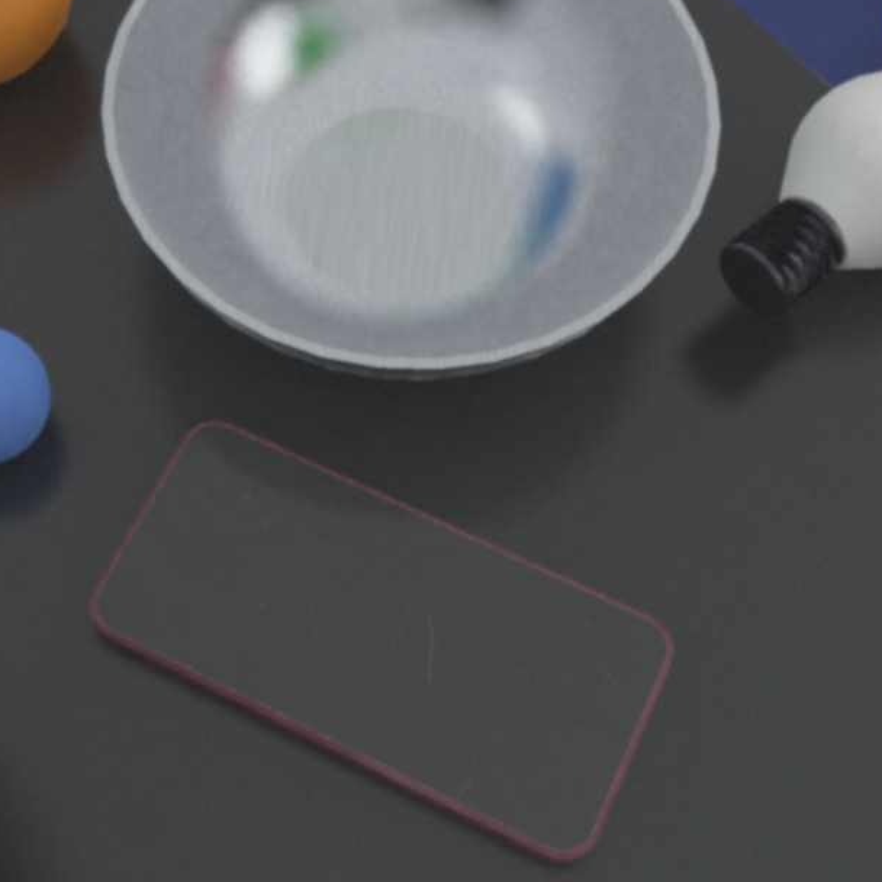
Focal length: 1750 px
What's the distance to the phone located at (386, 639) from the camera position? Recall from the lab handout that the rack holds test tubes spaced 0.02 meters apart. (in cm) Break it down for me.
True span ≈ 14.9 cm
Endpoints: (140, 512), (632, 755)
Span in pixels = √((632 - 140)² + (755 - 512)²) = 549 px
Distance from the camera = focal length × true span / span in pixels = 1750 × 14.9 / 549 = 47.5 cm
